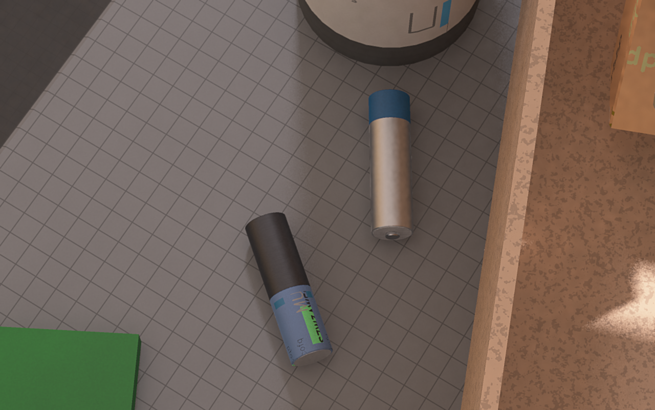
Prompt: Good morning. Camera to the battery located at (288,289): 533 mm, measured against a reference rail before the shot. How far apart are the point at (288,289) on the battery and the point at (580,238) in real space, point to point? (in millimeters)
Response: Straight line: 98 mm.

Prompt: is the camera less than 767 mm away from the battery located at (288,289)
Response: Yes

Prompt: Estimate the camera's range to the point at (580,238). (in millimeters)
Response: It's 551 mm away.

